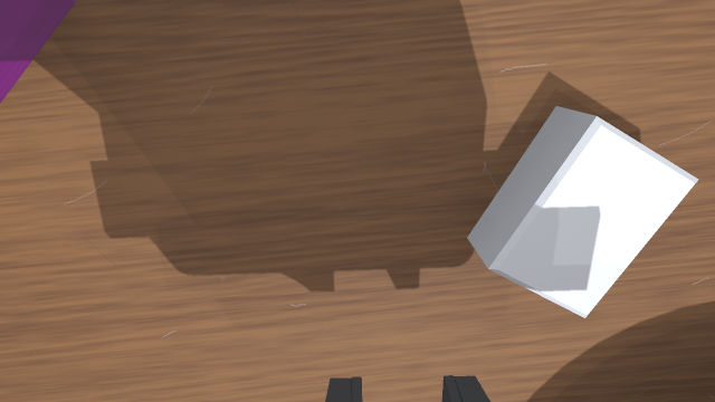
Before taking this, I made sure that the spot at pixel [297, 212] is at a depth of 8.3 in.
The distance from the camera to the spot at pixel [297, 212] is 8.3 in.
